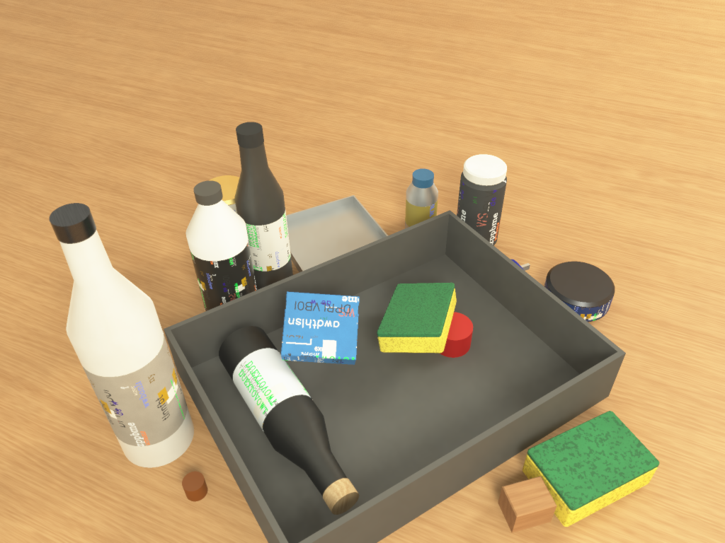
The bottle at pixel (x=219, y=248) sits 73 cm from the camera.
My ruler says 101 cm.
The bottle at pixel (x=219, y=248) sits 101 cm from the camera.
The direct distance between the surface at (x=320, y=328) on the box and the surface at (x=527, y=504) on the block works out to 37 cm.
